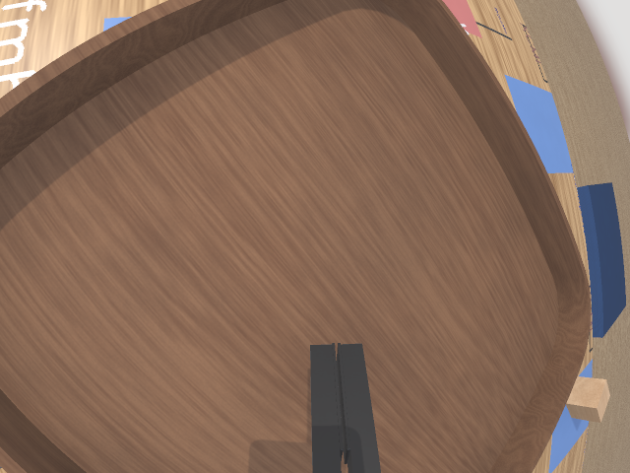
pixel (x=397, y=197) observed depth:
15.4 cm
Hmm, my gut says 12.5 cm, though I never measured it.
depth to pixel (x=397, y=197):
15.4 cm
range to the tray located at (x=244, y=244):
12 cm
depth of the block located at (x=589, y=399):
21.4 cm
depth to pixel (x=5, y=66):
8.6 cm
